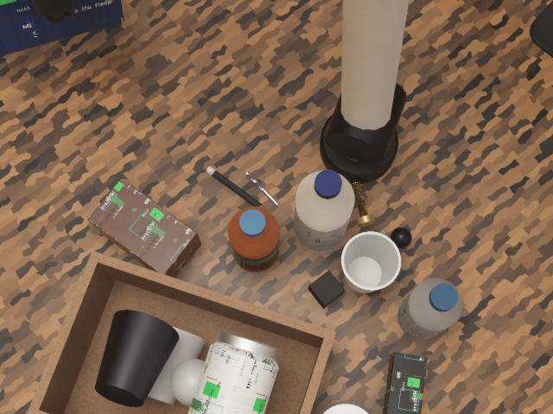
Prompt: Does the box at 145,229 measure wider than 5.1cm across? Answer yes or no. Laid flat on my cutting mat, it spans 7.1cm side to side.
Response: Yes

